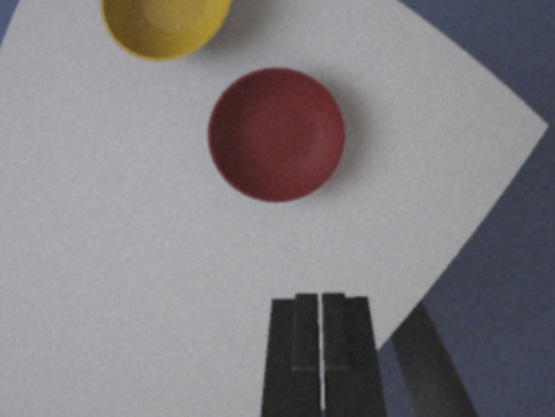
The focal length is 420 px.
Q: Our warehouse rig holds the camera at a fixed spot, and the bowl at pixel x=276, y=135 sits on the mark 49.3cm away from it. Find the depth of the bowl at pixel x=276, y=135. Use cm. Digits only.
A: 49.3
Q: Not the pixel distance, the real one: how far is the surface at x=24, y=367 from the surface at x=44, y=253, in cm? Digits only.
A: 28.1
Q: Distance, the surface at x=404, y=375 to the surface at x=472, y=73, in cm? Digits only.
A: 67.9
